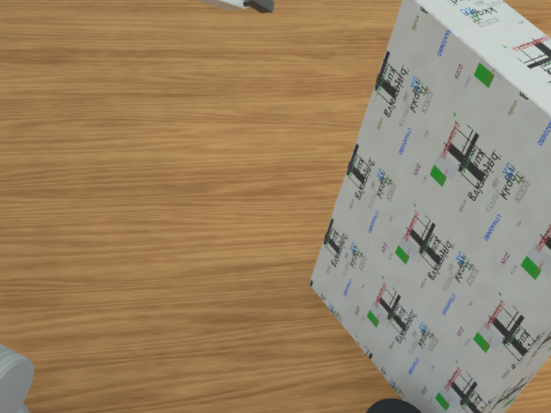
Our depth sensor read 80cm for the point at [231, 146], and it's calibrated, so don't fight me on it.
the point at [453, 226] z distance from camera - 52cm
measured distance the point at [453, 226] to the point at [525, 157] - 8cm
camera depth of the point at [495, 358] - 53cm
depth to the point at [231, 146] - 80cm
